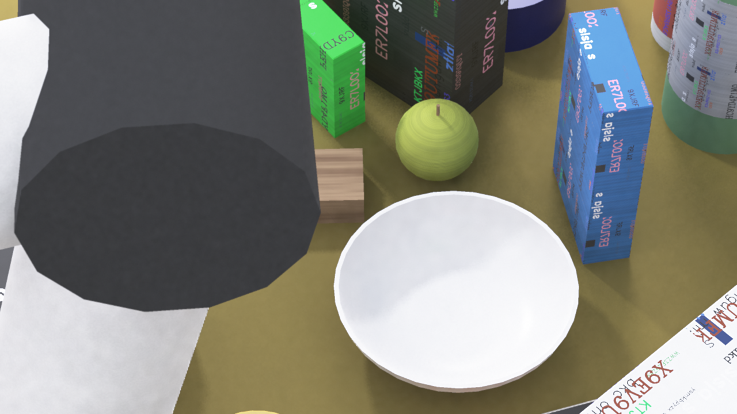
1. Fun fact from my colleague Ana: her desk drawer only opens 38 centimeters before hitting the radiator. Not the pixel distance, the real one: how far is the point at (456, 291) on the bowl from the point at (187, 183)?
about 77 centimeters
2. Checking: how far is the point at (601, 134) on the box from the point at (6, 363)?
about 61.1 centimeters
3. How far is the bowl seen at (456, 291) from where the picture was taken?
about 147.6 centimeters
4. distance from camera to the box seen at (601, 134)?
about 138.4 centimeters
